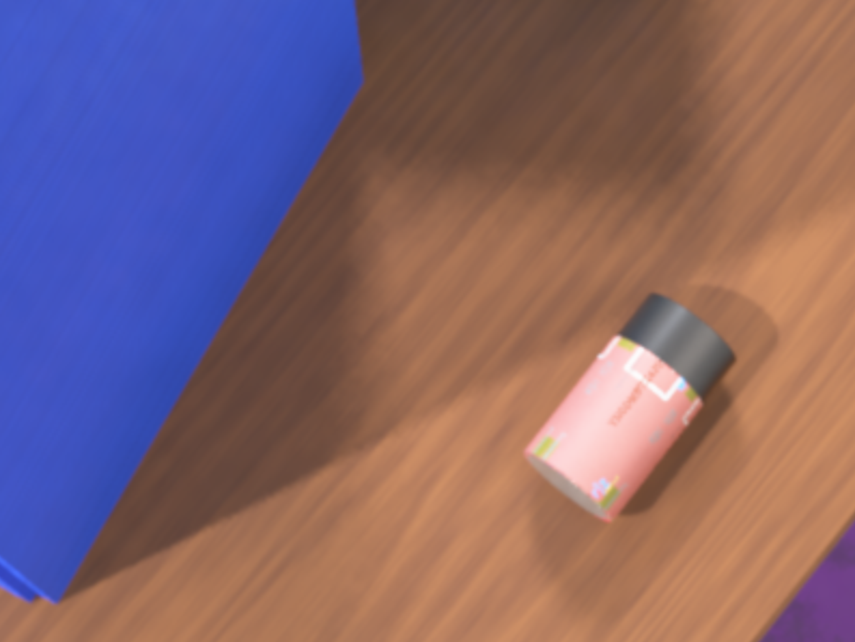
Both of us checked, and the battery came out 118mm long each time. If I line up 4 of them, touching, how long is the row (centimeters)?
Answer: 47.2 cm
